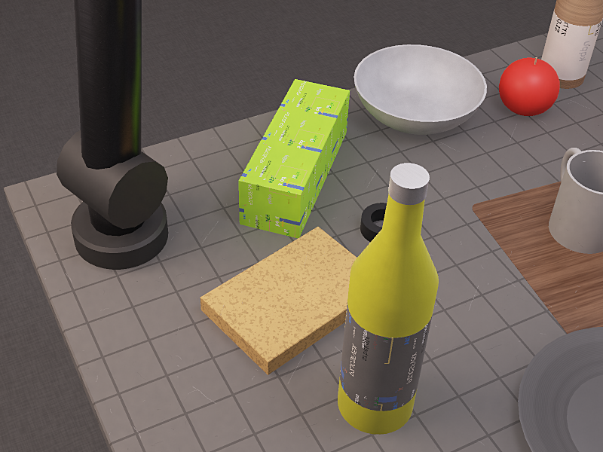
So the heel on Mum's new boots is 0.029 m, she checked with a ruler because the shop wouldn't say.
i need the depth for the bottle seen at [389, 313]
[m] 0.743
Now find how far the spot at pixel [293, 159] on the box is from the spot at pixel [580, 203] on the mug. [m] 0.332
